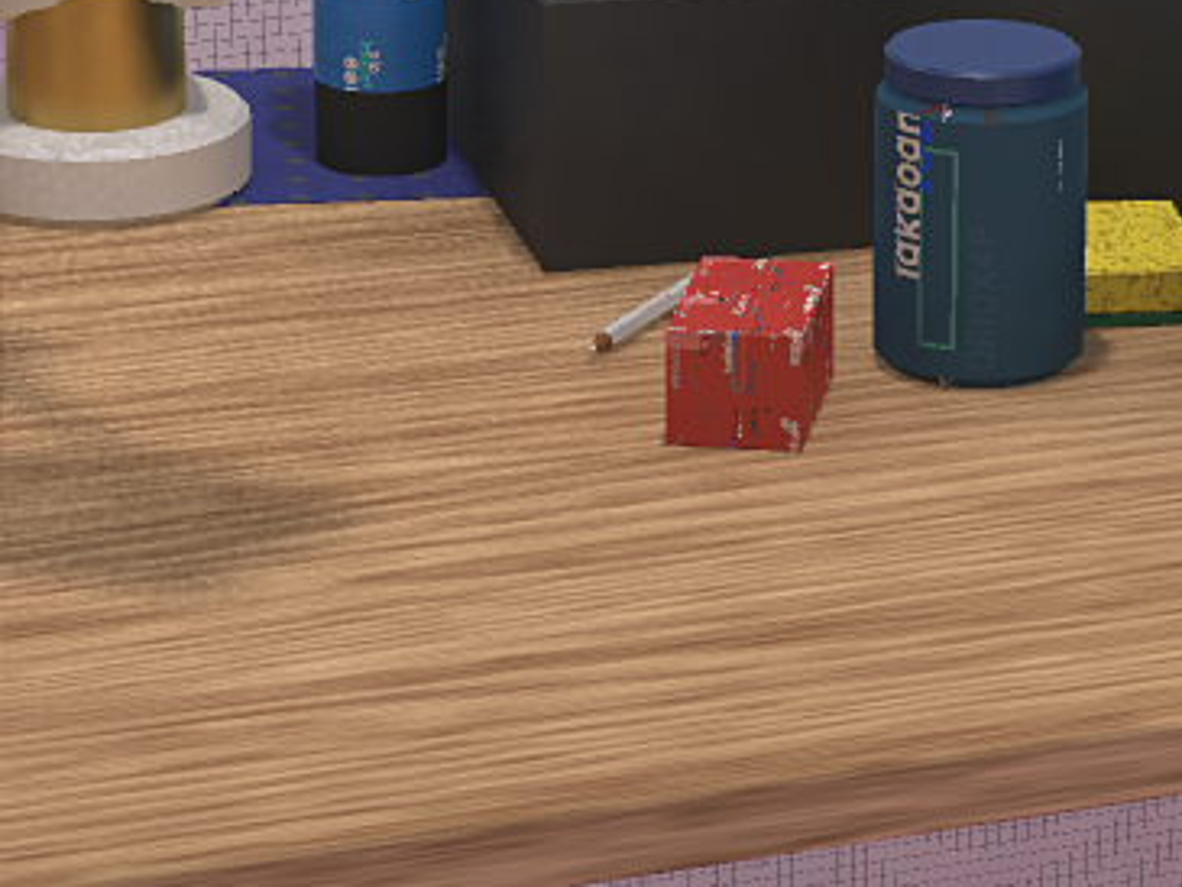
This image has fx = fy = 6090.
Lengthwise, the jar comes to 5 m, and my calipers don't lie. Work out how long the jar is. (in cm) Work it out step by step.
5 m can't be right, so I'll go by the picture.
Distance from the camera ≈ 249.0 cm
Endpoints: (978, 387), (982, 21)
Size in the image = √((982 - 978)² + (387 - 21)²) = 366 px
True size = distance from the camera · size in the image / focal length = 249.0 · 366 / 6090 = 15.0 cm
